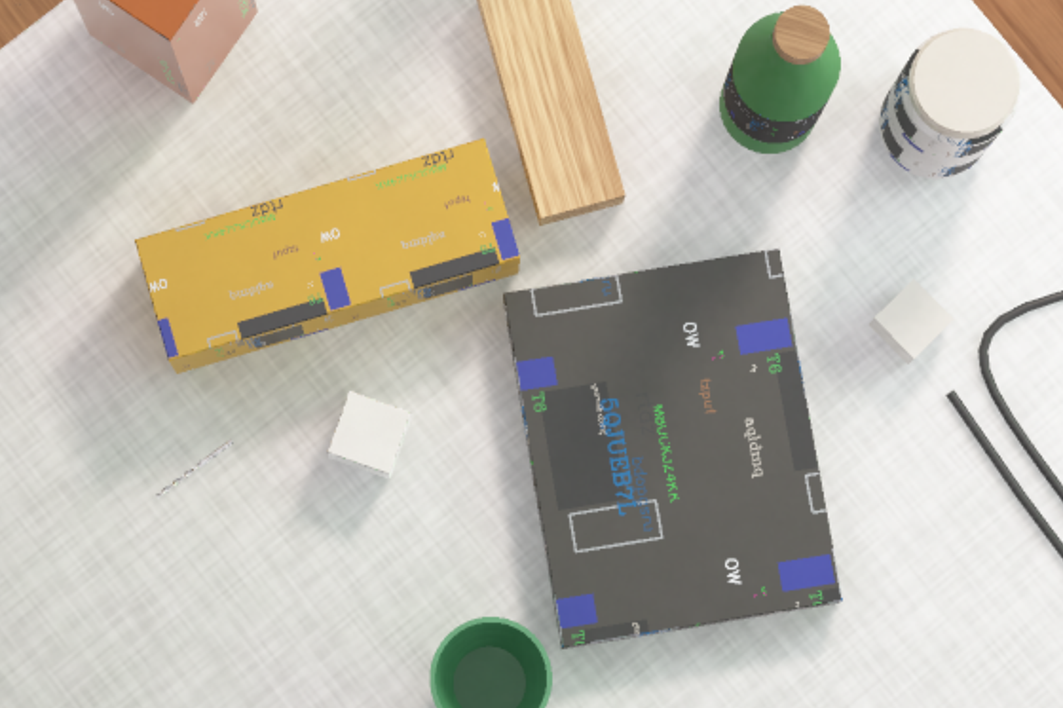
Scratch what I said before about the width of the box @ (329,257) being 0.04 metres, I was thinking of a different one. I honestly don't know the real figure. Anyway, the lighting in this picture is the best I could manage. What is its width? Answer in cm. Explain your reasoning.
Distance from the camera ≈ 229.4 cm
Endpoints: (309, 190), (348, 323)
Size in pixels = √((348 − 309)² + (323 − 190)²) = 139 px
Focal length ≈ 3970 px
Real size = distance from the camera × size in pixels ÷ focal length = 229.4 × 139 ÷ 3970 = 8.0 cm
